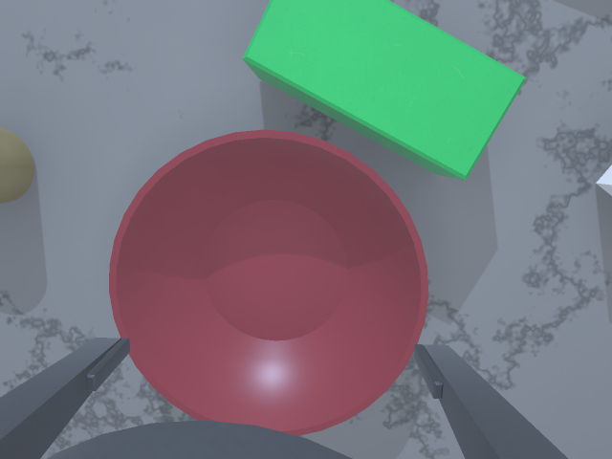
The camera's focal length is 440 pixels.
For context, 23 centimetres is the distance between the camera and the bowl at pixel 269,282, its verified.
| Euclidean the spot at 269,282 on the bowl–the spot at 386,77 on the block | 11.7 centimetres |
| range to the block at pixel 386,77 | 16.8 centimetres |
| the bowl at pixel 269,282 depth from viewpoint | 23 centimetres |
